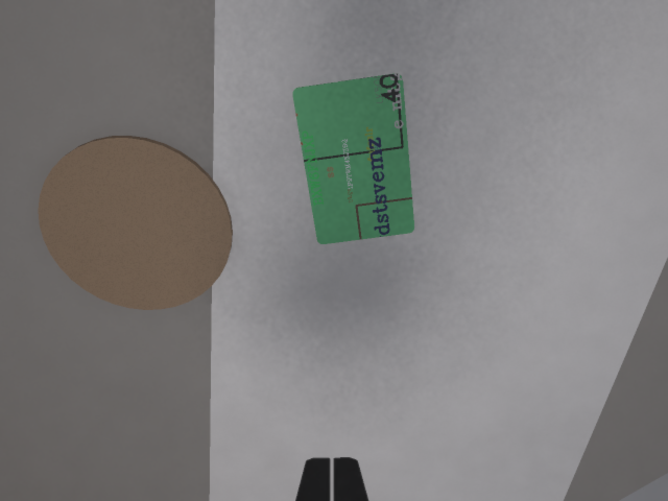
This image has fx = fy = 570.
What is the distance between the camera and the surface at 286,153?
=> ~11.4 inches
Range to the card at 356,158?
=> ~11.5 inches
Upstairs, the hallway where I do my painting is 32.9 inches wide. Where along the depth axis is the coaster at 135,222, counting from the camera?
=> ~11.9 inches
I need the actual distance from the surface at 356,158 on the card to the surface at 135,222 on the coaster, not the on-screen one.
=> ~4.8 inches
